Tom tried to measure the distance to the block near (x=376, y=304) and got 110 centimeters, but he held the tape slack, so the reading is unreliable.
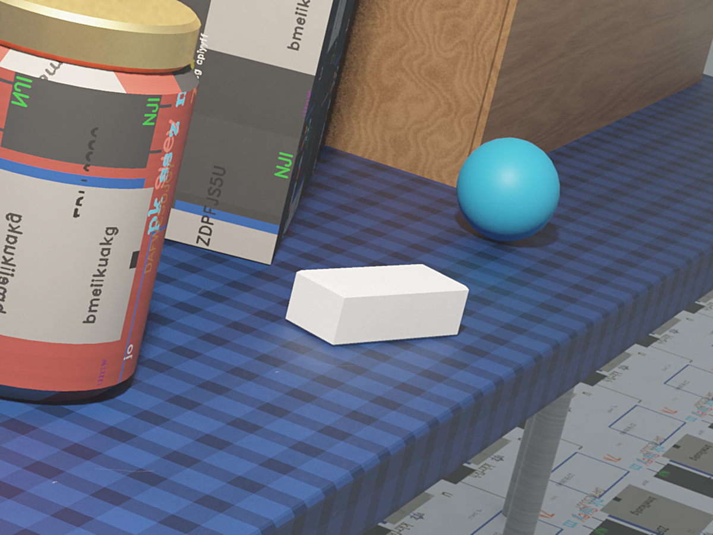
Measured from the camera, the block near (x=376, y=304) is 87 centimeters away.
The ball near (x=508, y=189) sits 104 centimeters from the camera.
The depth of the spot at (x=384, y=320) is 88 centimeters.
